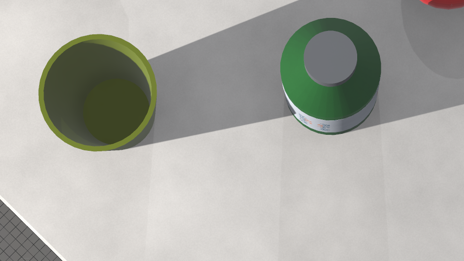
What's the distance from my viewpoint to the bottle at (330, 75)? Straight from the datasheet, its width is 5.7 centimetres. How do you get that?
Physical size = 5.7 cm, as given
Edges: (281, 76), (380, 76)
Size in pixels = 380 - 281 = 99 px
Focal length ~ 1830 px
Depth = focal length * physical size / size in pixels = 1830 * 5.7 / 99 = 105.4 cm
